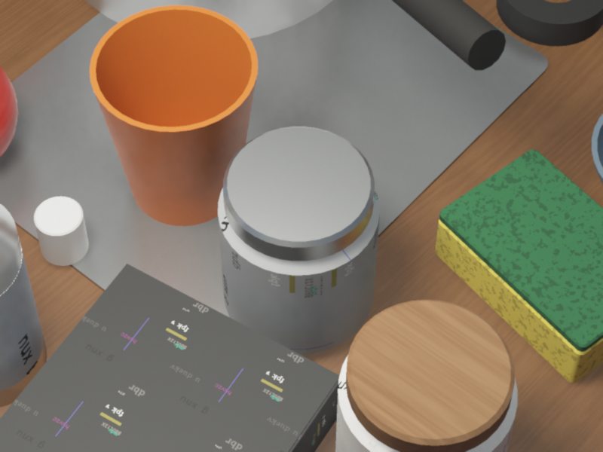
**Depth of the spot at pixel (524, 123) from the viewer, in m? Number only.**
0.887

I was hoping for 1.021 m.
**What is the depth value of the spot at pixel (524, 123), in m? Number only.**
0.887

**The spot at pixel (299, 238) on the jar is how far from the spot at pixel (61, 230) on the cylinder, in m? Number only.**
0.149

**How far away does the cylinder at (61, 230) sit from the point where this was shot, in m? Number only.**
0.805

